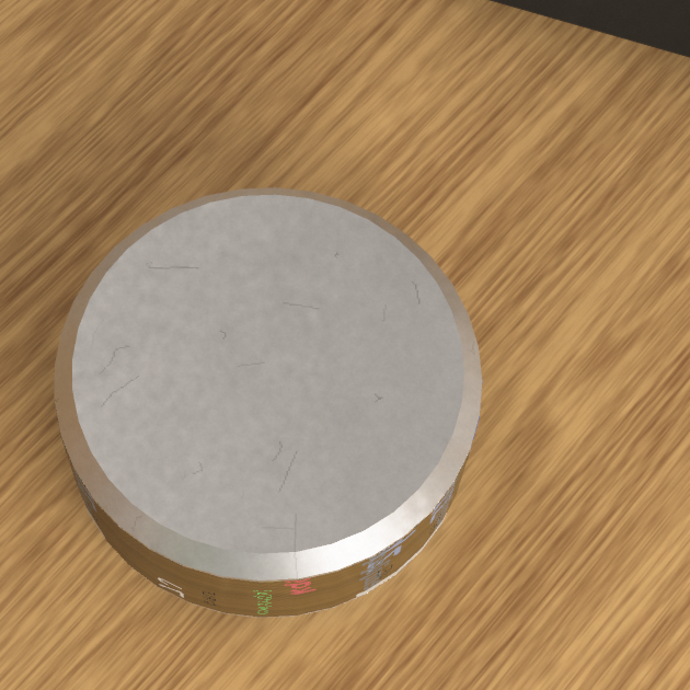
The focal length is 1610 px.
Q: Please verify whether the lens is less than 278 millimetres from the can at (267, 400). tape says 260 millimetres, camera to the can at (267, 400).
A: yes
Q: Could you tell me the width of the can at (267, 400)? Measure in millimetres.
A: 69 millimetres
